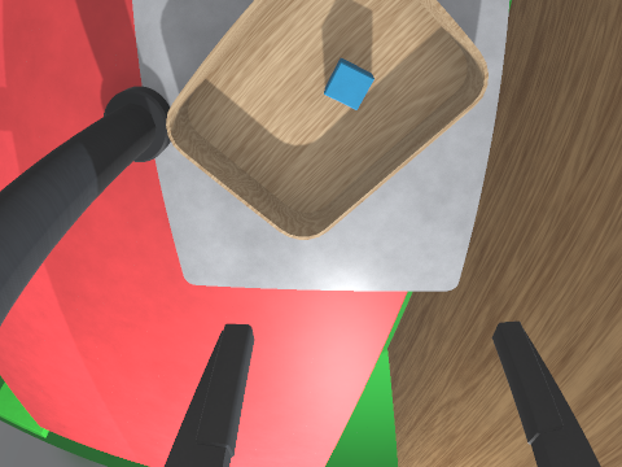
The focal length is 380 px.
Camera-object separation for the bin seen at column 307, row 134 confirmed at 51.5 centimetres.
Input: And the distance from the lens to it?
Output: 51.5 centimetres
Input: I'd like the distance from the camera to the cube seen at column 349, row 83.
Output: 42.8 centimetres
